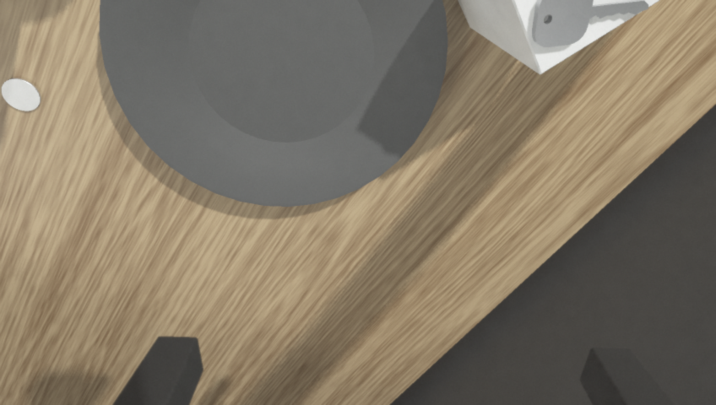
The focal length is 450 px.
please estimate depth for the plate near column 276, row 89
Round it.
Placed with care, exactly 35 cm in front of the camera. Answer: 35 cm
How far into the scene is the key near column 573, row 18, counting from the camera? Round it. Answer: 24 cm
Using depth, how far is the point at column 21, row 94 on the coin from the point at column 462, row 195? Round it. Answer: 38 cm
